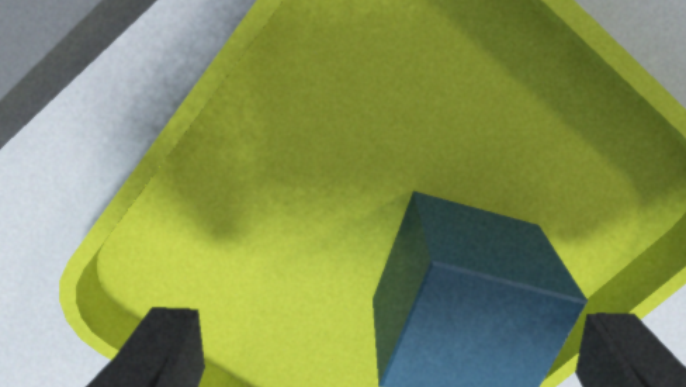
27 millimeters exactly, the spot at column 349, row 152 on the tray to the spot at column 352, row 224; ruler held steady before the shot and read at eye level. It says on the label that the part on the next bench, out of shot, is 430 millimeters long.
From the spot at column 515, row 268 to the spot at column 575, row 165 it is 50 millimeters.
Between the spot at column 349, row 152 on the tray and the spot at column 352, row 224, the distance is 27 millimeters.
